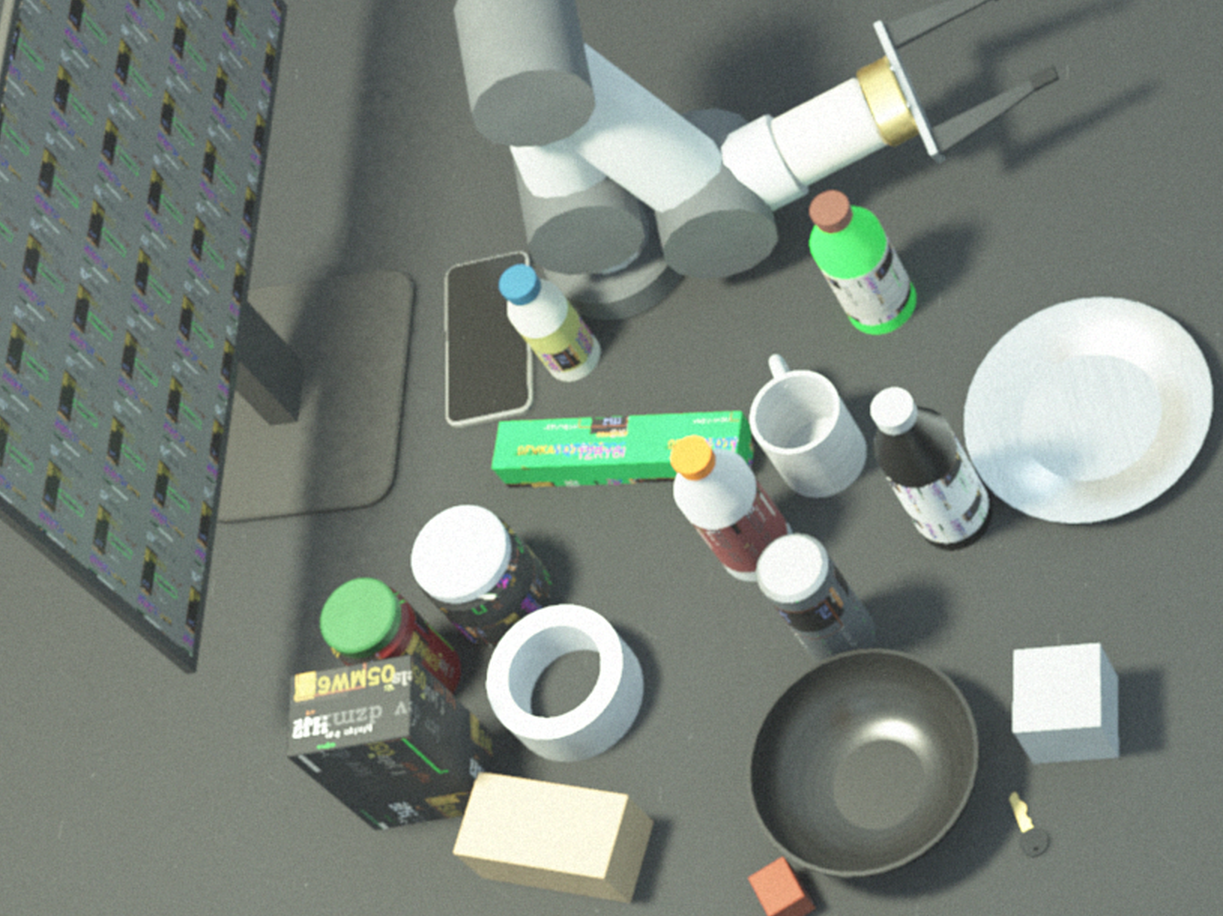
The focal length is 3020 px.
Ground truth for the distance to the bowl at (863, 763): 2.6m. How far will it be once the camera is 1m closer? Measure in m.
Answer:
1.6
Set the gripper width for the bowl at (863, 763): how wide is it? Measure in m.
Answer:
0.2
